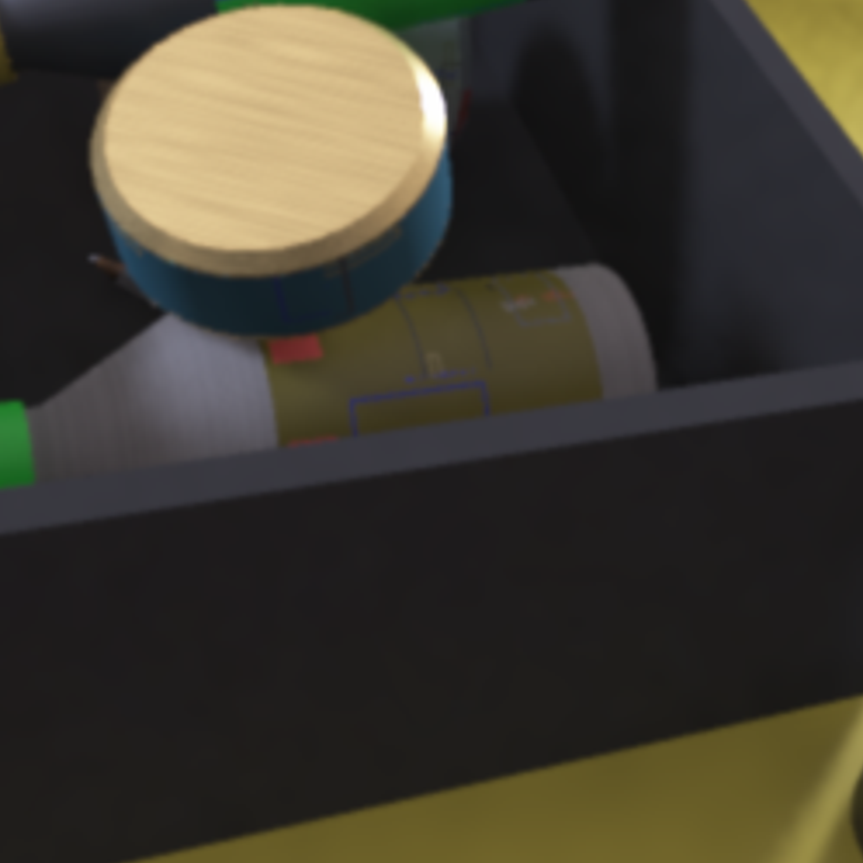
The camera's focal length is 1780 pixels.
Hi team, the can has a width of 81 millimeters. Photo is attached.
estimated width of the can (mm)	81
